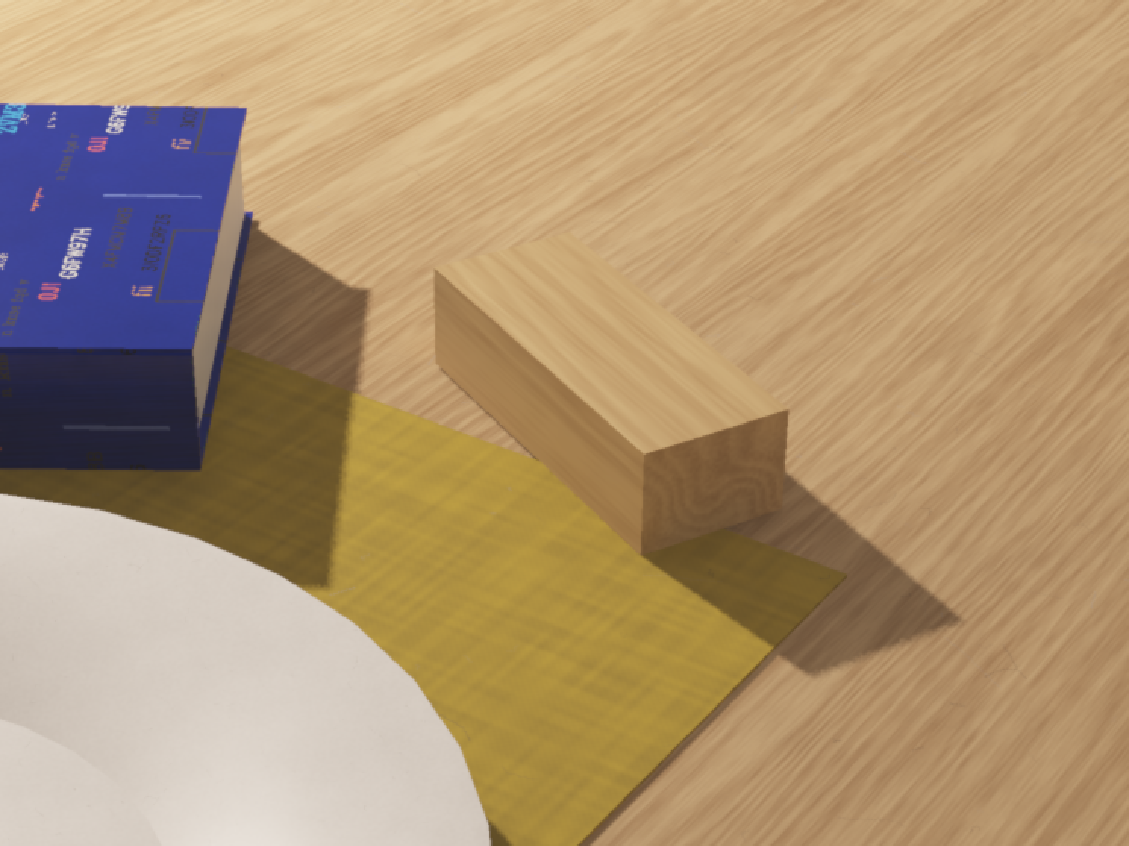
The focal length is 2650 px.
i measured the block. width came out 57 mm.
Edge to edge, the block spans 57 mm.
